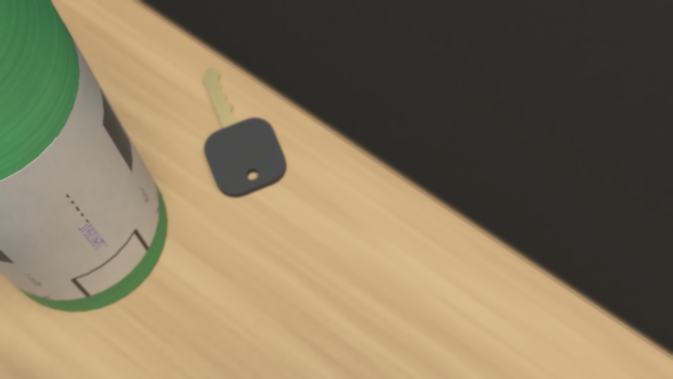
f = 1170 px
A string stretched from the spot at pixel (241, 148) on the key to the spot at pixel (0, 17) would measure 15.1 cm.
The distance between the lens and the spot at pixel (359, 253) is 39.6 cm.
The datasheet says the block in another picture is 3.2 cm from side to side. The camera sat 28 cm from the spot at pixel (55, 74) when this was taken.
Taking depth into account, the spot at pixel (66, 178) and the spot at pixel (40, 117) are 3.1 cm apart.
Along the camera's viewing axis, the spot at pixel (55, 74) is 28 cm out.
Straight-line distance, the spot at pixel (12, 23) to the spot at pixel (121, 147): 7.8 cm.
